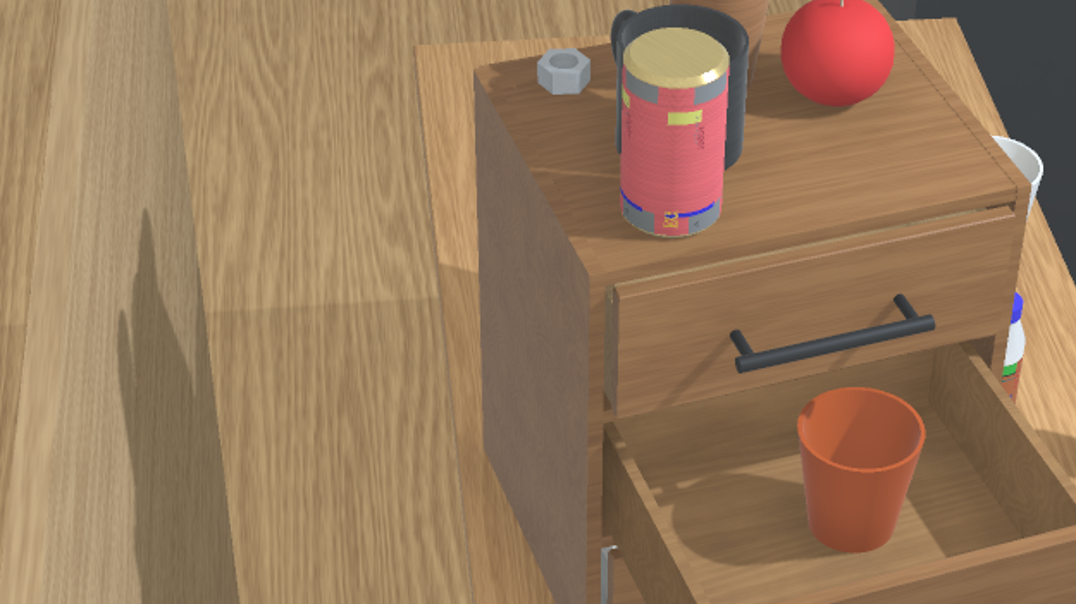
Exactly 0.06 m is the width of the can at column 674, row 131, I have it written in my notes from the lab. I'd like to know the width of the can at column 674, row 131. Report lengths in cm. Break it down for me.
Physical span ≈ 6.0 cm (given)
Answer: 6.0 cm
